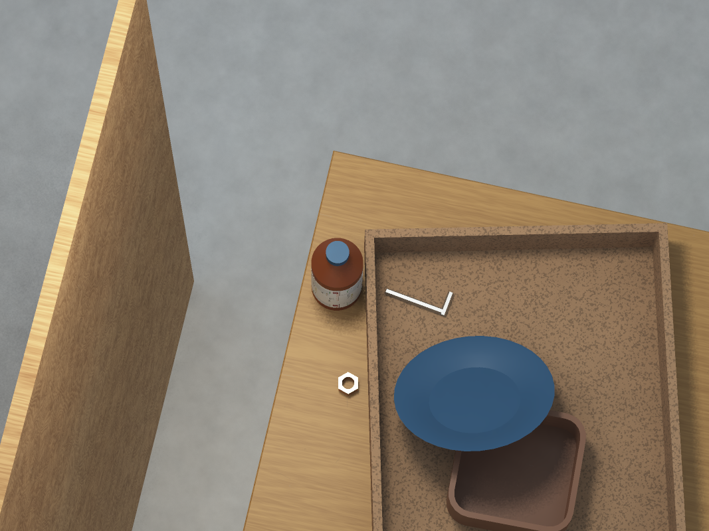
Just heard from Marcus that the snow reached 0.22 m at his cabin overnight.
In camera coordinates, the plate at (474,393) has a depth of 3.5 m.
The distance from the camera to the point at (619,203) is 4.5 m.
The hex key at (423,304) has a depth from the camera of 3.5 m.
